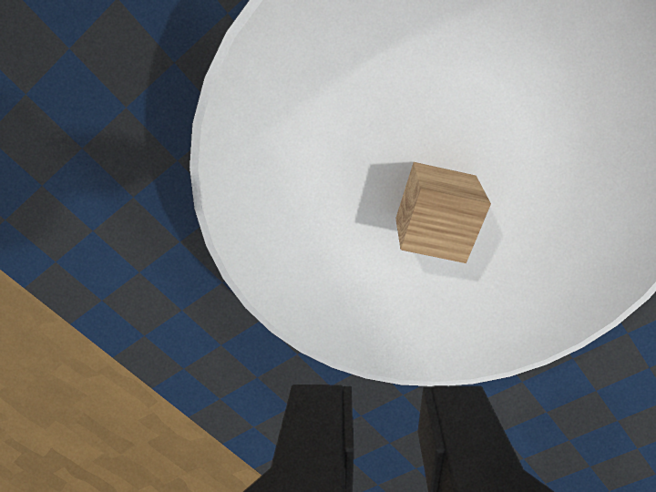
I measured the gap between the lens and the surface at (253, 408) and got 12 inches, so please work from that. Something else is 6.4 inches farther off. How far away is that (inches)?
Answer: That would be 18.4 inches.
